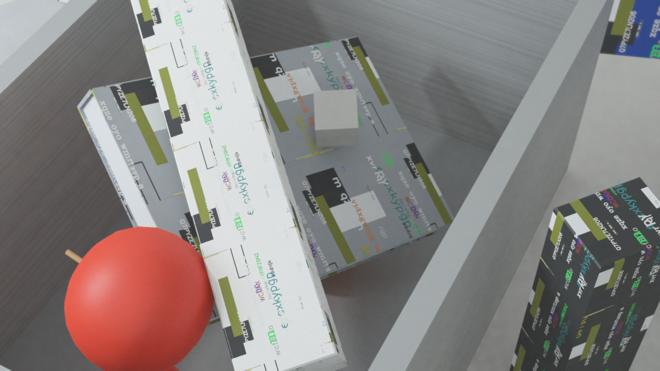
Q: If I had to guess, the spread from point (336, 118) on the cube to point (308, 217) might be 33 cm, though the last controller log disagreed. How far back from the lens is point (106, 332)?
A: Around 43.5 cm.
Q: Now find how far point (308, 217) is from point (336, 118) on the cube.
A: Around 5.6 cm, point to point.
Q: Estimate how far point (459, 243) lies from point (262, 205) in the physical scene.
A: Around 8.9 cm.
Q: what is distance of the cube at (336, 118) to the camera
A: Its depth is about 56.1 cm.
